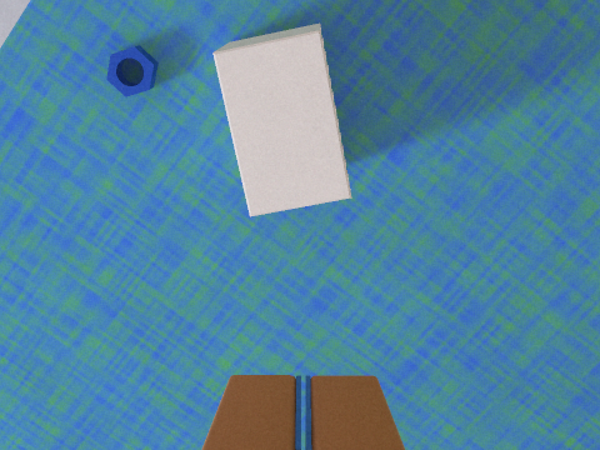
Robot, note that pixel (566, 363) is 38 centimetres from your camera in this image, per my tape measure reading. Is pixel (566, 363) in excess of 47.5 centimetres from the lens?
No.

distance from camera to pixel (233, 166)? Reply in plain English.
Depth: 35.5 centimetres.

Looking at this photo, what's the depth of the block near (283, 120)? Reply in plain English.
28.9 centimetres from the camera.

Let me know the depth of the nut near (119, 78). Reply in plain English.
33.5 centimetres.

